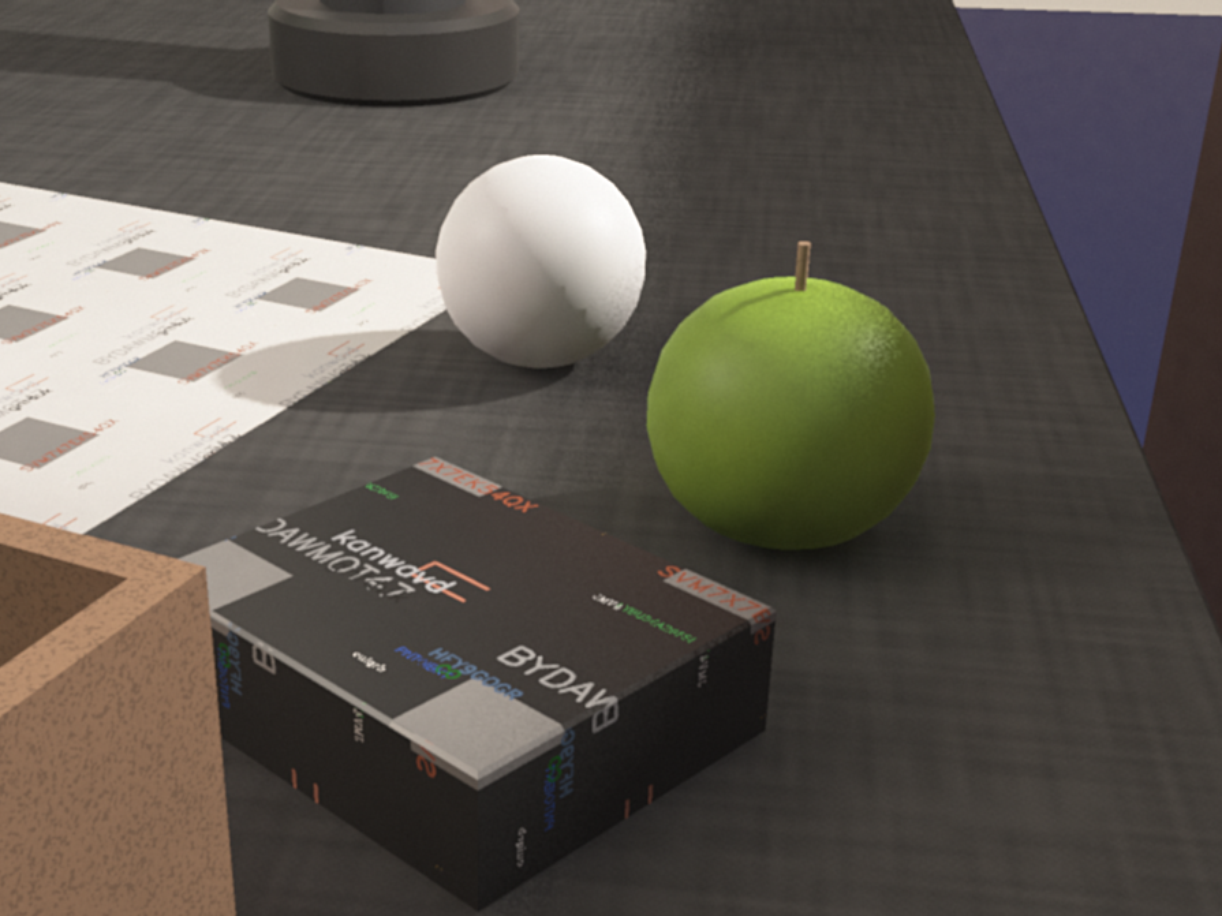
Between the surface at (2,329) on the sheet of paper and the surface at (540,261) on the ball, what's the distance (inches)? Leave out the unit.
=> 6.6
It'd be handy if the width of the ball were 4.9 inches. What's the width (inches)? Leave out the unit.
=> 2.1
